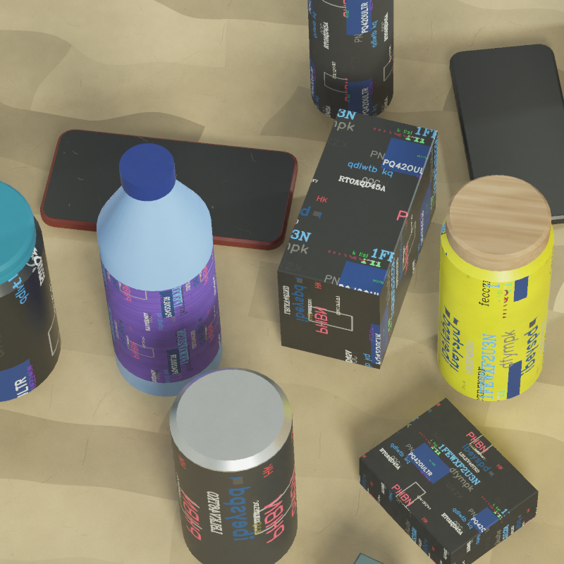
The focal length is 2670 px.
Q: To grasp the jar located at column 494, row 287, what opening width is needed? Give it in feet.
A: 0.2
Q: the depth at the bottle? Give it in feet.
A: 4.9
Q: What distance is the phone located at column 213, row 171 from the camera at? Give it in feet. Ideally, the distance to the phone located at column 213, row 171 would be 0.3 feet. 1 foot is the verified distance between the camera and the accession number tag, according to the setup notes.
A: 5.5
